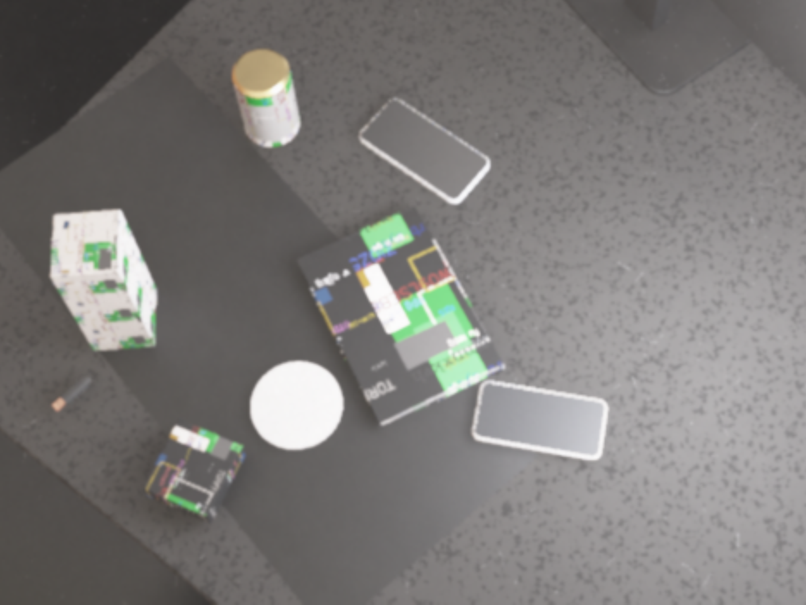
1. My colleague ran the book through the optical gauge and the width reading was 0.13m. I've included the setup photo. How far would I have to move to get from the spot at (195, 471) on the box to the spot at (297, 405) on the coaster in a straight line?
~0.12m.
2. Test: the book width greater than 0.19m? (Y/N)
N.
